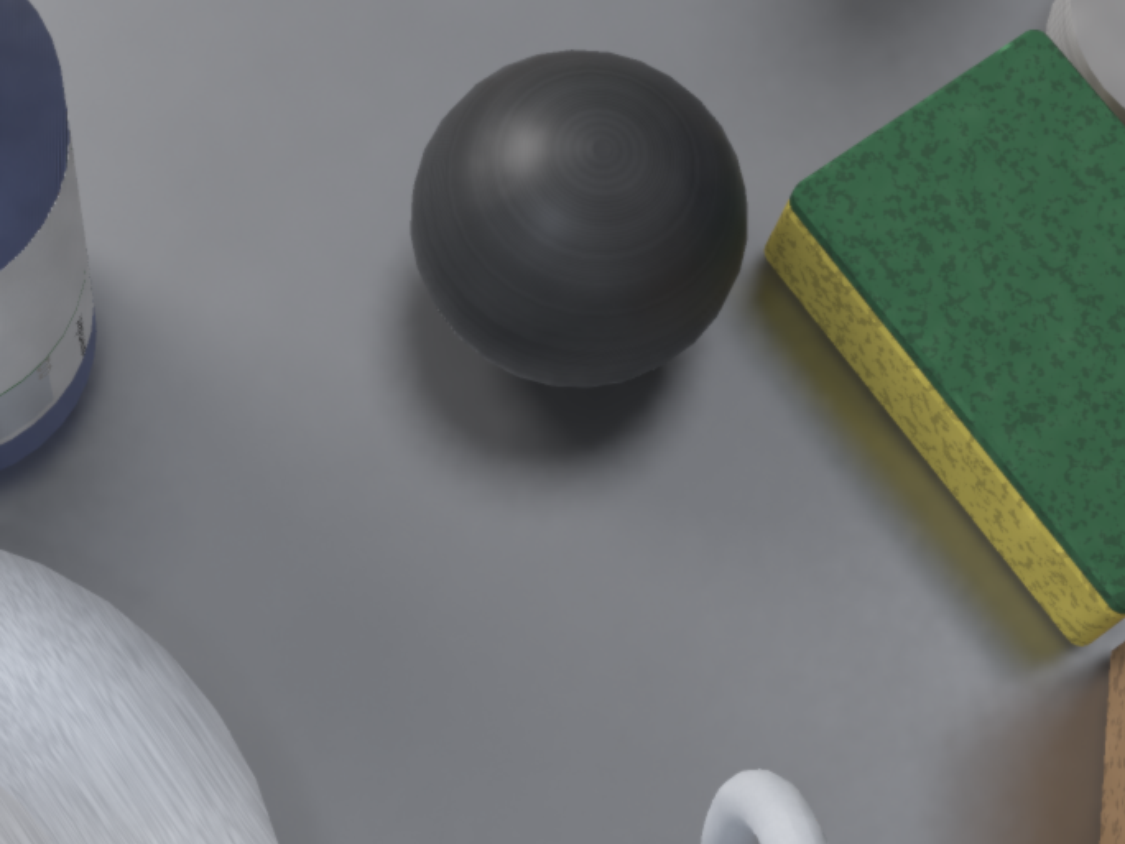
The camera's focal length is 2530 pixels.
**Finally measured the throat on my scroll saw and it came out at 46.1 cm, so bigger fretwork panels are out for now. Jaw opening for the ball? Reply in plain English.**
Close to 6.5 cm.

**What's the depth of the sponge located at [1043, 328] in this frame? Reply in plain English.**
The sponge located at [1043, 328] sits about 50.5 cm away.

